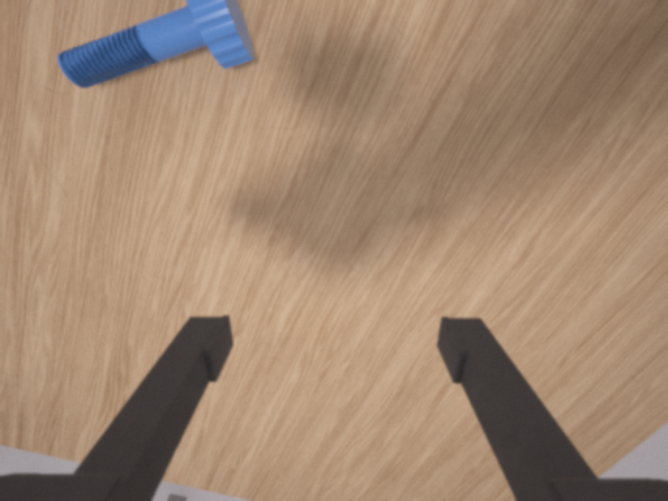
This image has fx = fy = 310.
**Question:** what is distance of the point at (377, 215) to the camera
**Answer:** 252 mm

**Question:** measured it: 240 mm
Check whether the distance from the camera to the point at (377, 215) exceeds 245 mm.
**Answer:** nope

